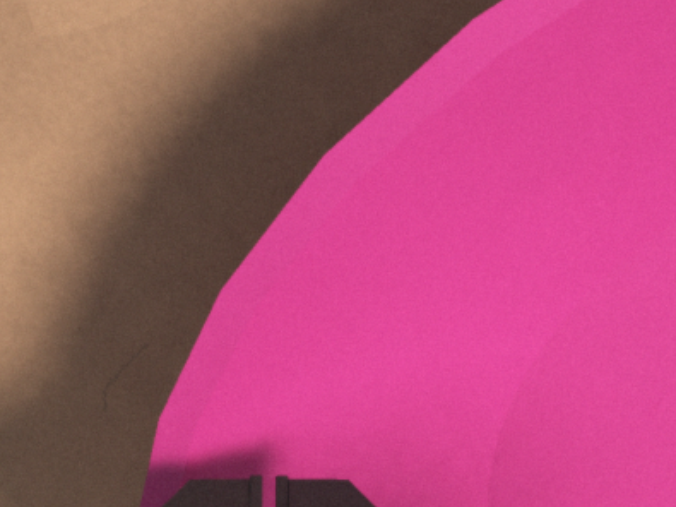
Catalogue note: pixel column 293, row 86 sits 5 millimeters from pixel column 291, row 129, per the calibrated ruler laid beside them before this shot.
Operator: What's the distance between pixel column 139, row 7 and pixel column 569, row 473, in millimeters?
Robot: 76
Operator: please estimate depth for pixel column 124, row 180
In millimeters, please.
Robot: 127
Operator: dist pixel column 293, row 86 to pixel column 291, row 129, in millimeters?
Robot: 5
